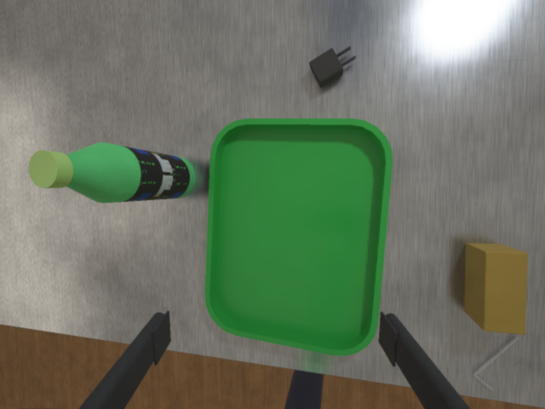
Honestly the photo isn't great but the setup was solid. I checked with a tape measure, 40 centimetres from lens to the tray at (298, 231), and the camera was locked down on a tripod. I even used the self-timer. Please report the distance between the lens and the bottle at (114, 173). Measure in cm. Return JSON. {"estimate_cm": 28.9}
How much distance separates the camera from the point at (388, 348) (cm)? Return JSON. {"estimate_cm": 13.9}
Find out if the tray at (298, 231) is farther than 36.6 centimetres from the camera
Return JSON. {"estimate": true}
